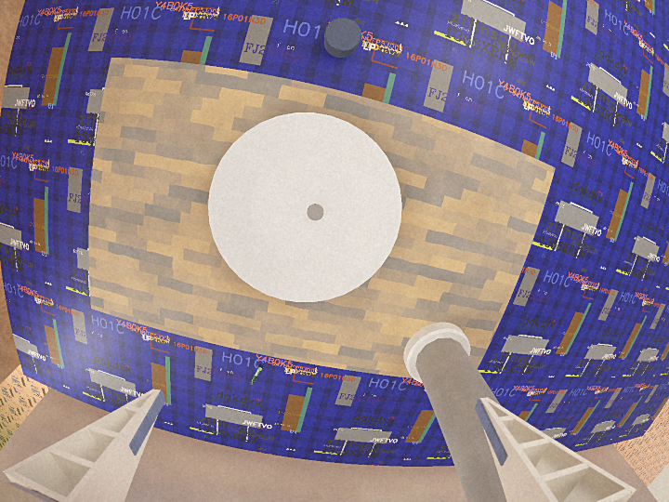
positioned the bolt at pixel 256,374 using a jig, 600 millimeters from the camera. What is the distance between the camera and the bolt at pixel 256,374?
600 millimeters
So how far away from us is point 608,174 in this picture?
527 millimeters
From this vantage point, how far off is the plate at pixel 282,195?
502 millimeters
